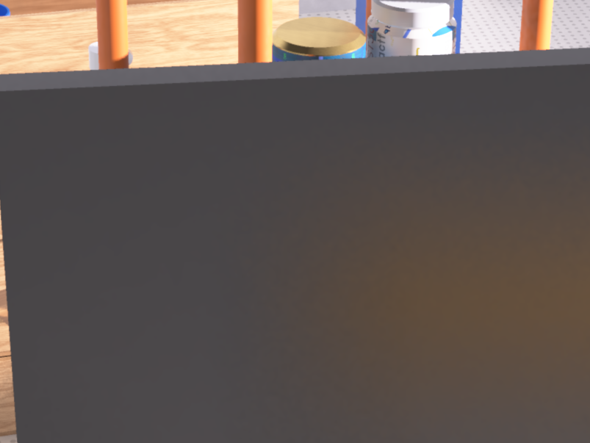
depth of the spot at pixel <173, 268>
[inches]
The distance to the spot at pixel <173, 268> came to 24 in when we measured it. 24 in
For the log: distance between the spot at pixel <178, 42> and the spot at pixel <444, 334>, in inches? 49.3 in
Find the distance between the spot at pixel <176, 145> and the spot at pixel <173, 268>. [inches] 1.8 in
